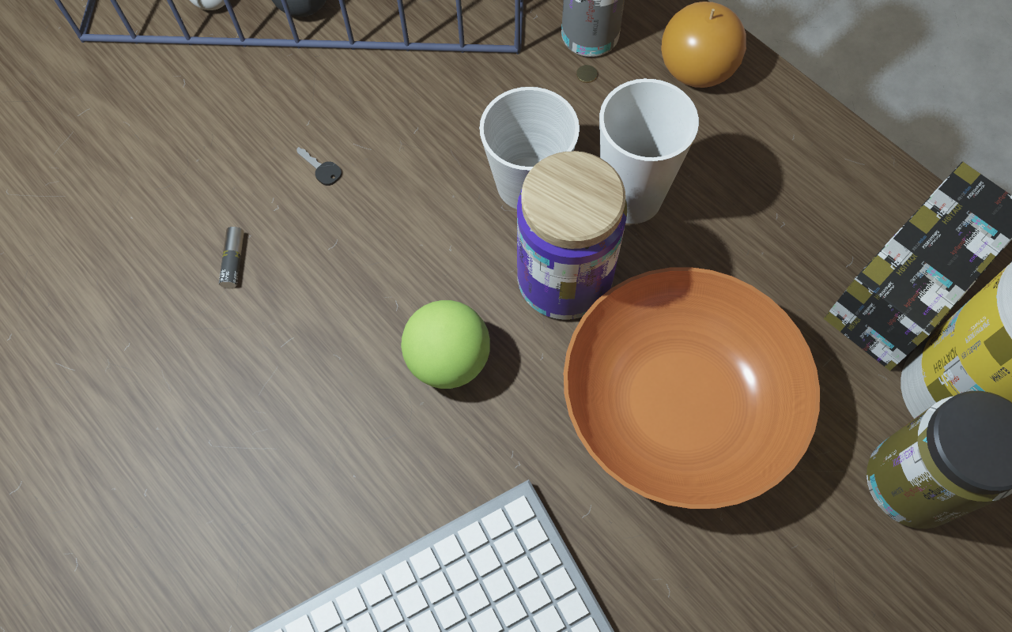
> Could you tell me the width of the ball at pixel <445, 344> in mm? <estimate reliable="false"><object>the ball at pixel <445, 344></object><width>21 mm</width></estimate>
65 millimetres
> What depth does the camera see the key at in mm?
787 millimetres
